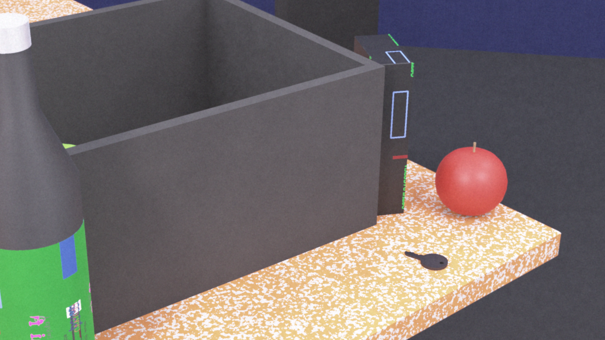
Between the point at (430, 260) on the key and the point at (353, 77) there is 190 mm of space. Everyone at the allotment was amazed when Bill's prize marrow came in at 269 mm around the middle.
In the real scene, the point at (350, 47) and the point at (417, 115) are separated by 631 mm, point to point.
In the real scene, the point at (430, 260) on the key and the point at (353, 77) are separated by 190 mm, point to point.
